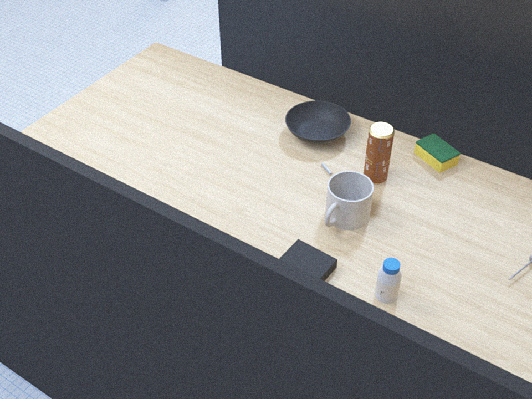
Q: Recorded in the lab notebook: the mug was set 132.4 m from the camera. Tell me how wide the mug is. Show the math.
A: 132.4 m can't be right, so I'll go by the picture.
Depth ≈ 132.4 cm
Edge pixels: (326, 197), (370, 203)
Span in the image = √((370 − 326)² + (203 − 197)²) = 44 px
Focal length ≈ 670 px
Real span = depth × span in the image / focal length = 132.4 × 44 / 670 = 8.7 cm
